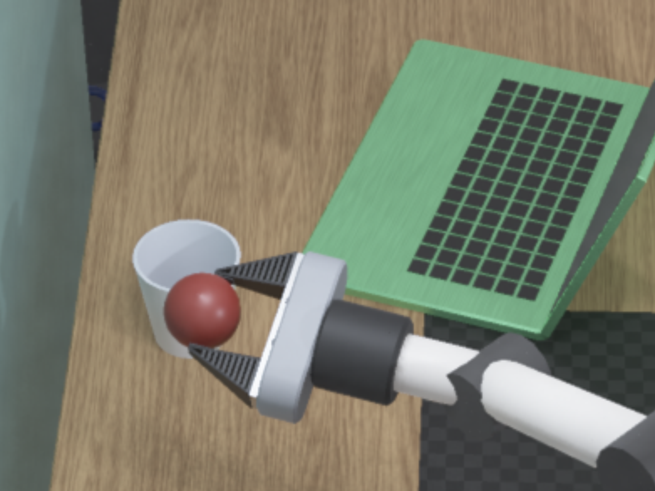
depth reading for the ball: 2.3 m
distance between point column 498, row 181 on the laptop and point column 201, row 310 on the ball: 0.5 m
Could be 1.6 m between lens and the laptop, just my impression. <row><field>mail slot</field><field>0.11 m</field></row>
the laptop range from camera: 2.7 m
